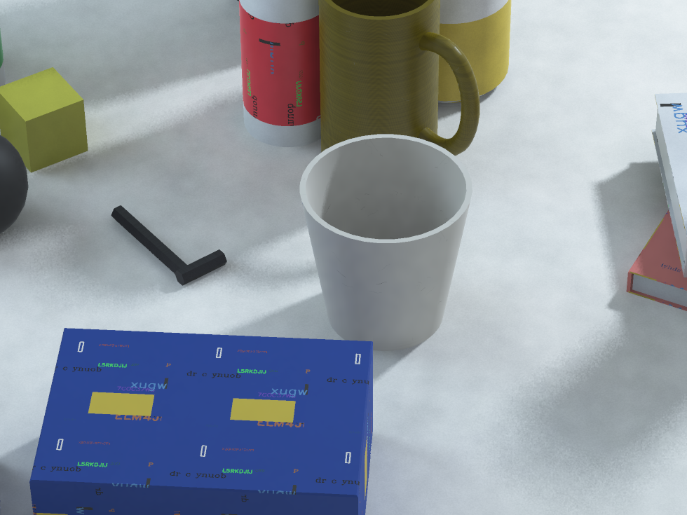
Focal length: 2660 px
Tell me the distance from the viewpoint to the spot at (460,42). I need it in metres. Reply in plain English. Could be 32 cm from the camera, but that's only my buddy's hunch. It's 1.49 m away.
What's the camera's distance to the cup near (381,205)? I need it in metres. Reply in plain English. Its depth is about 1.39 m.
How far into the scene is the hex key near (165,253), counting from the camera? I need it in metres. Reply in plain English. 1.41 m.
